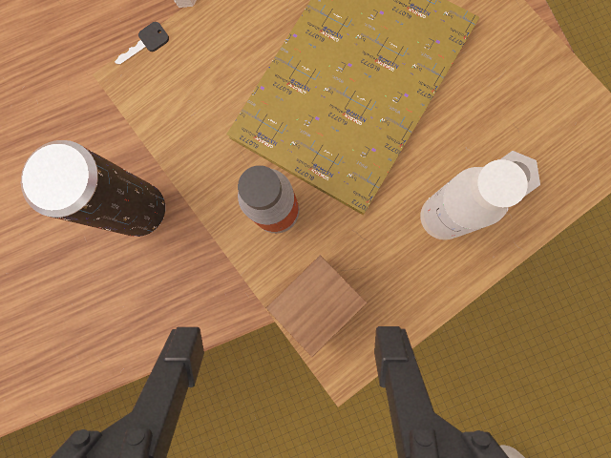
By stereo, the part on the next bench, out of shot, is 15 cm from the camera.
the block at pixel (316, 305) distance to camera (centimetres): 33
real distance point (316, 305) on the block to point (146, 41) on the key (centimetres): 32
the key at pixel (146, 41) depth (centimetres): 44
